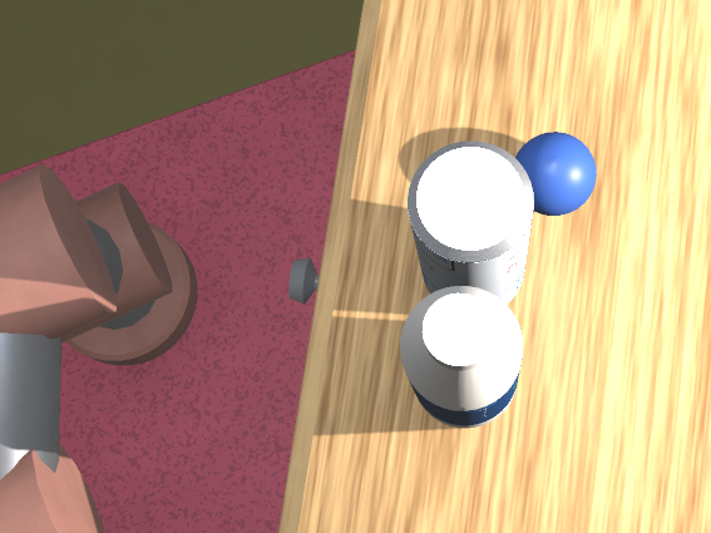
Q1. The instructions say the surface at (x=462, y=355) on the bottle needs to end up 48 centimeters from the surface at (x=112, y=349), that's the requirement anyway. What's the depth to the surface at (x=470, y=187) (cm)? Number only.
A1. 52

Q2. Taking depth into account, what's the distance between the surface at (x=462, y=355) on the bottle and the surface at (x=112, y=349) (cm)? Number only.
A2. 53

